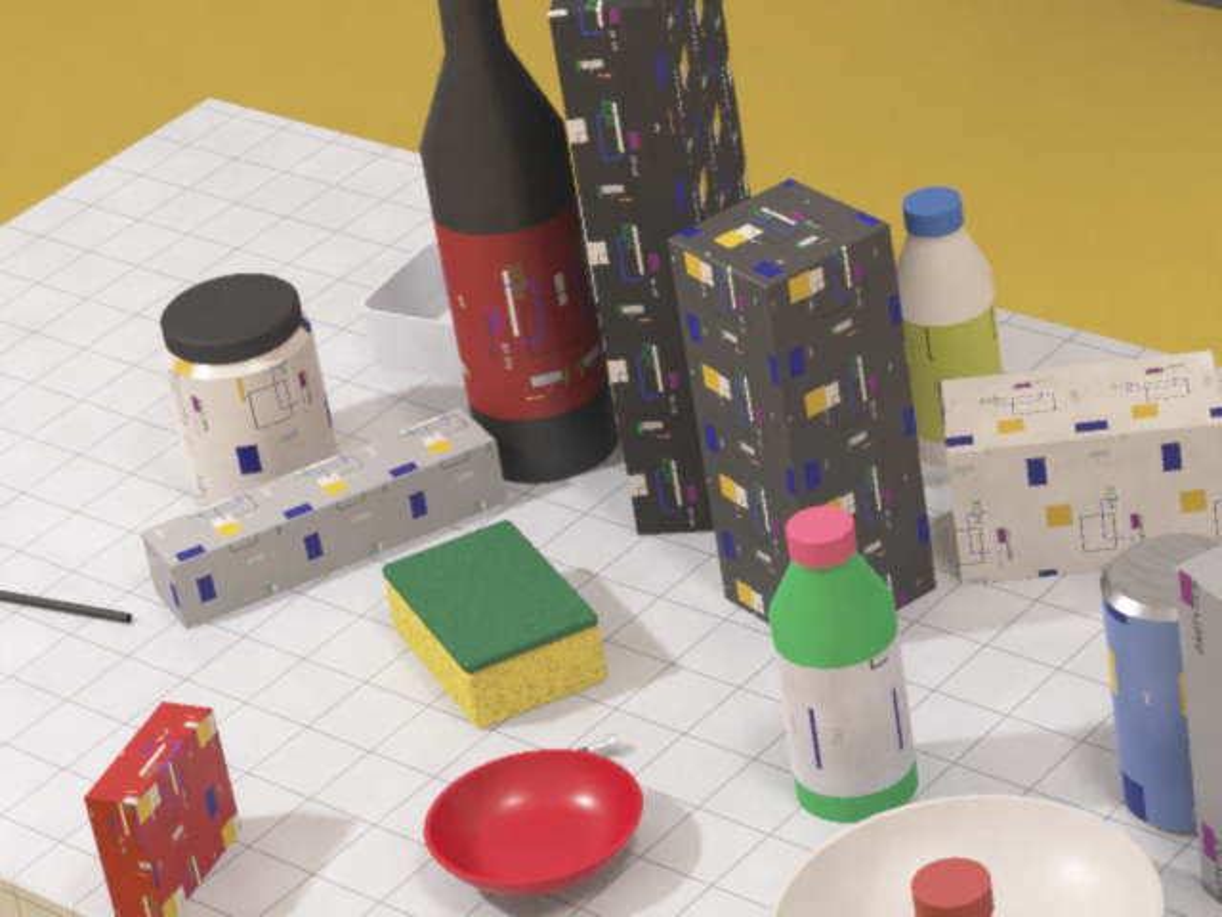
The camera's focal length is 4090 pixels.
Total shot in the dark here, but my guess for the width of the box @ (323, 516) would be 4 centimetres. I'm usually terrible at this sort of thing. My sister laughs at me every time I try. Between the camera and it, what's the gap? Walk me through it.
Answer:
True span ≈ 5.5 cm
Endpoints: (306, 467), (345, 565)
Span in pixels = √((345 - 306)² + (565 - 467)²) = 105 px
Depth = focal length · true span / span in pixels = 4090 · 5.5 / 105 = 214.2 cm
